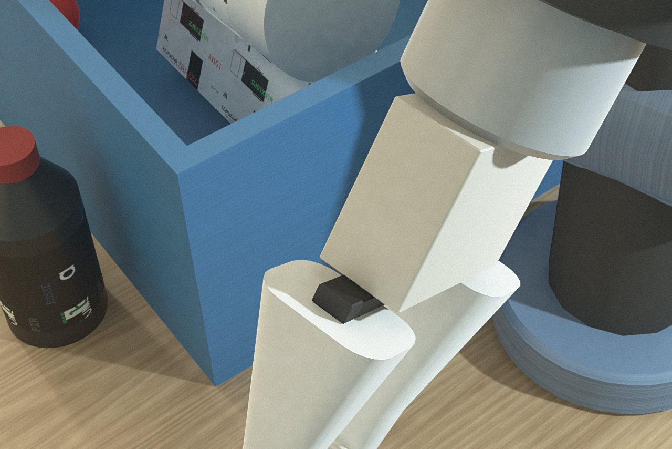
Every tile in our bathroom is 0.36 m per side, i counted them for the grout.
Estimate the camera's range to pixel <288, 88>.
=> 0.747 m
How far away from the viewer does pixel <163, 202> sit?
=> 0.61 m
